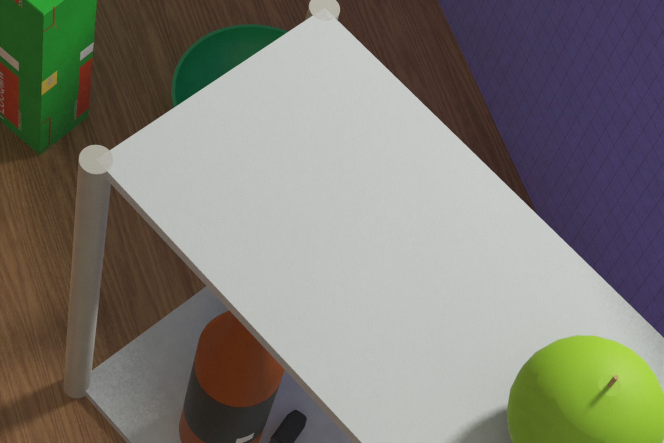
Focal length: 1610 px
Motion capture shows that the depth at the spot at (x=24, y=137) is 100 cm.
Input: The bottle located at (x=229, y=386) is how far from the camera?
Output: approximately 81.9 cm
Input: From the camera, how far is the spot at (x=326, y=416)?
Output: approximately 94.2 cm
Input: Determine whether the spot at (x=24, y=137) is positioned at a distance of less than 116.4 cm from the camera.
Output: yes
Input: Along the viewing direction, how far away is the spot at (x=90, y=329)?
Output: approximately 85.2 cm
